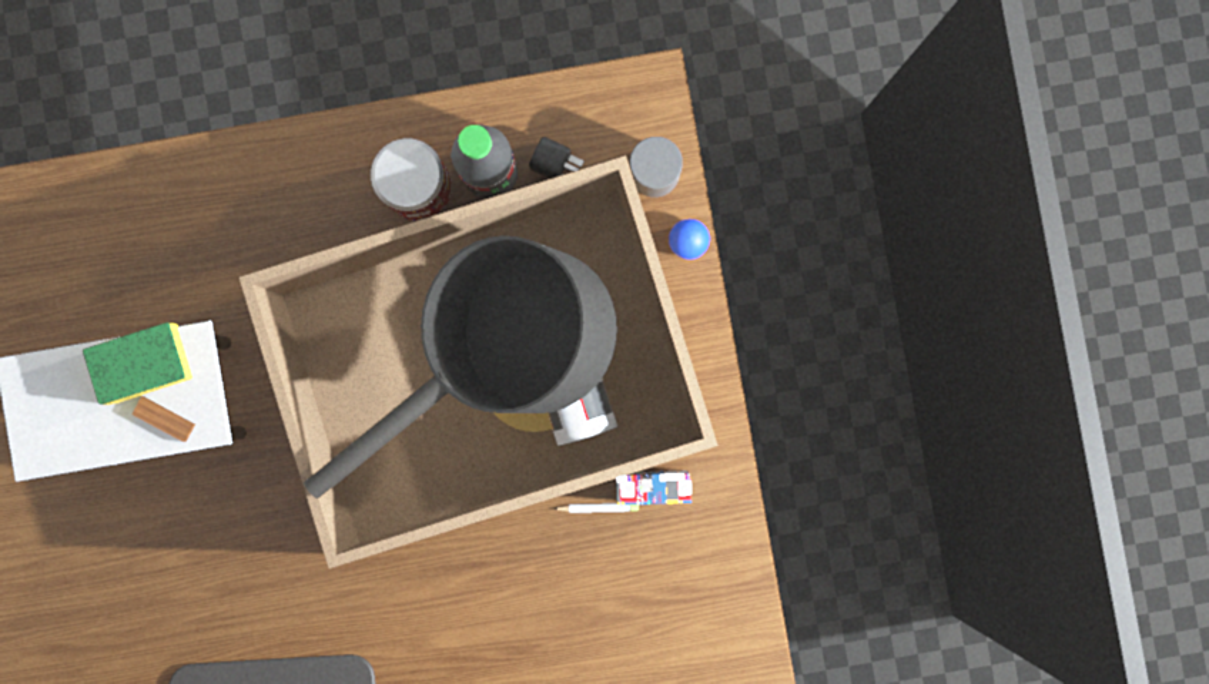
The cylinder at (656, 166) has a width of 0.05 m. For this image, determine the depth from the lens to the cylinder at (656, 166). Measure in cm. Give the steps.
Real size ≈ 5.0 cm, as given
Edges: (630, 167), (680, 167)
Size in the image = 680 - 630 = 50 px
Focal length ≈ 1810 px
Depth = focal length · real size / size in the image = 1810 · 5.0 / 50 = 181.0 cm
